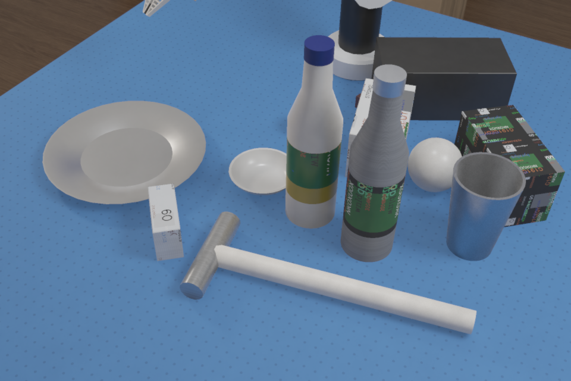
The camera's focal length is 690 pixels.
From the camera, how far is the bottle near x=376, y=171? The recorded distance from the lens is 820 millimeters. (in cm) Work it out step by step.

Depth ≈ 82.0 cm (from the question)
So the depth is 82.0 cm.
